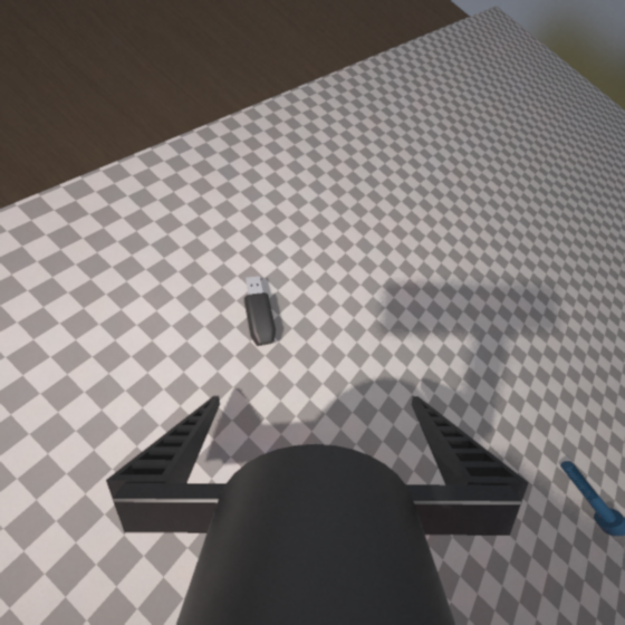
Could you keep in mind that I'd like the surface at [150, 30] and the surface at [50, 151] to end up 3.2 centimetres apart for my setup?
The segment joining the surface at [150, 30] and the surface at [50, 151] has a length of 105.9 centimetres.
